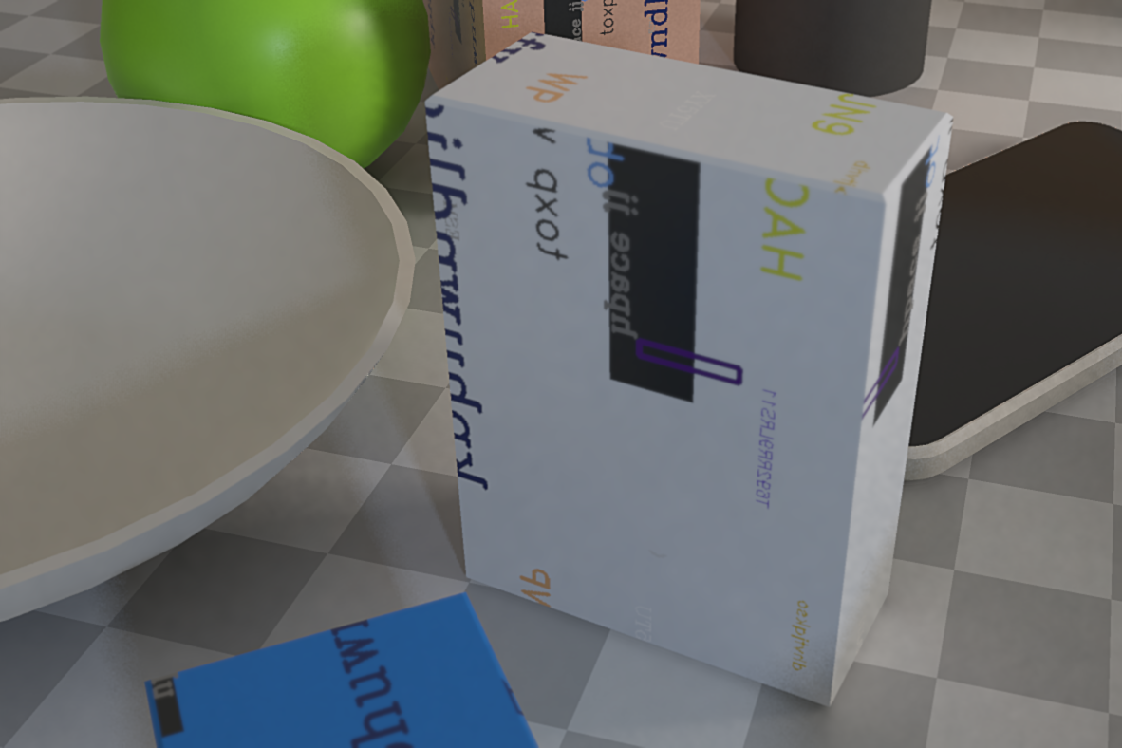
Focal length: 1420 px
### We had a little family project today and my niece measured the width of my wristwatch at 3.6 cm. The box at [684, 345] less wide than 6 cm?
no

